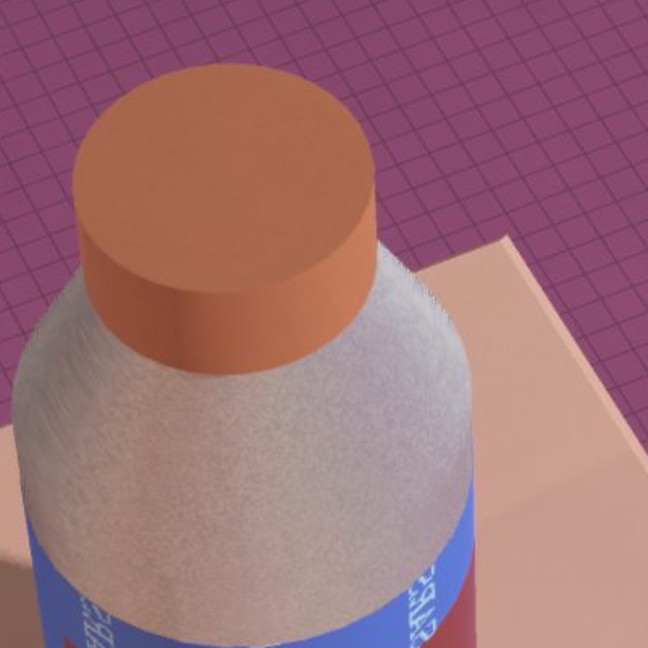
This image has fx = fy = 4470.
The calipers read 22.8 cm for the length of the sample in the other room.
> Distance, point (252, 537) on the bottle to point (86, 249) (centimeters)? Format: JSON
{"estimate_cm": 3.5}
